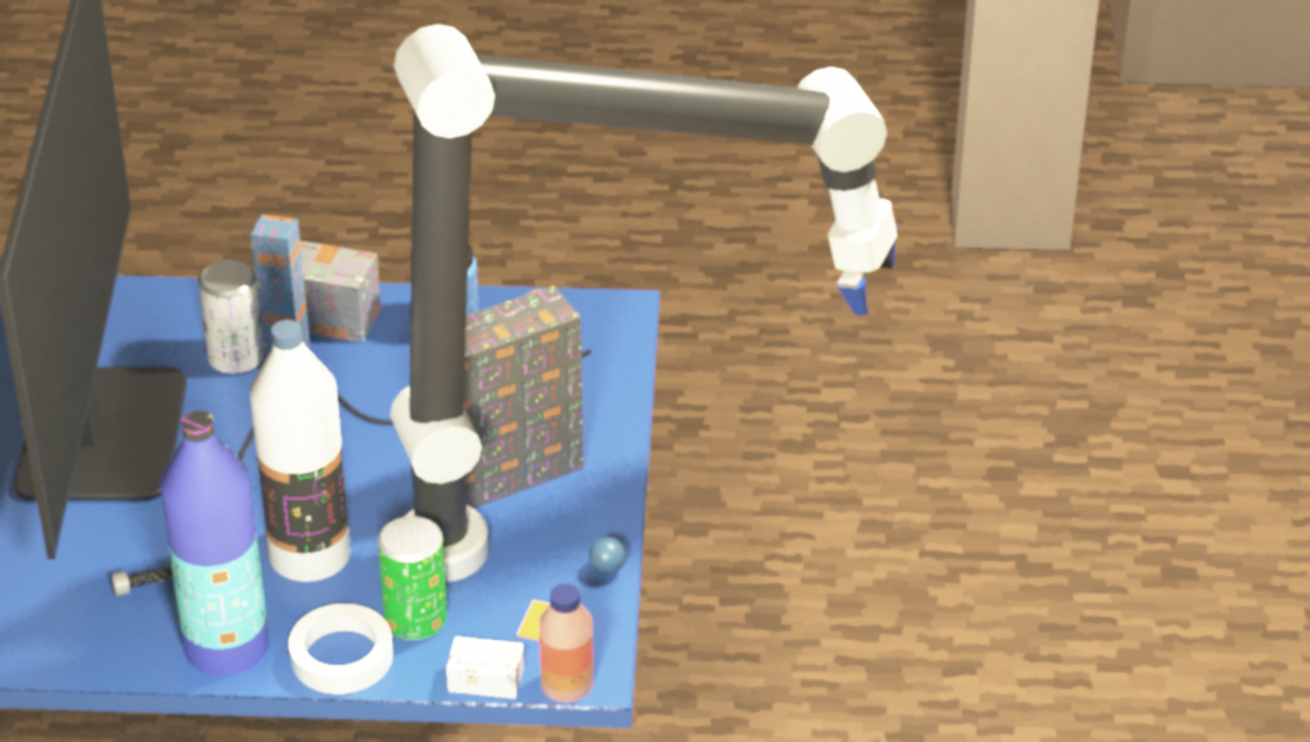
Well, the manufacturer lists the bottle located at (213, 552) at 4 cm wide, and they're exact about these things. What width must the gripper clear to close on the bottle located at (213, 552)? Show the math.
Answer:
Real size: about 4.0 cm (given)
Answer: 4.0 cm
